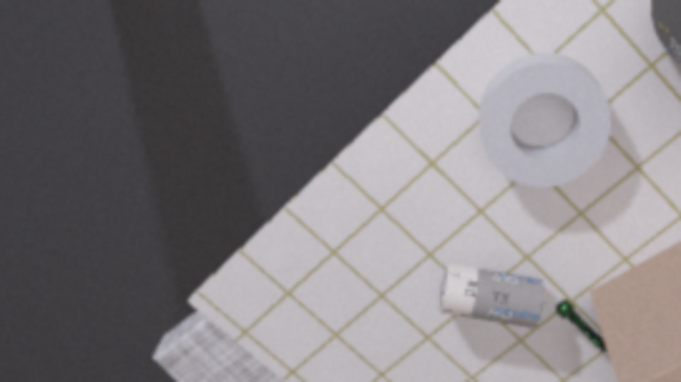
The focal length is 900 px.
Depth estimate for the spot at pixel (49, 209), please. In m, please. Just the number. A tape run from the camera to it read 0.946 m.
0.946
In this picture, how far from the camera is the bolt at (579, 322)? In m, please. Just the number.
0.333
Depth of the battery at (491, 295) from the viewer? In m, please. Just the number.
0.319
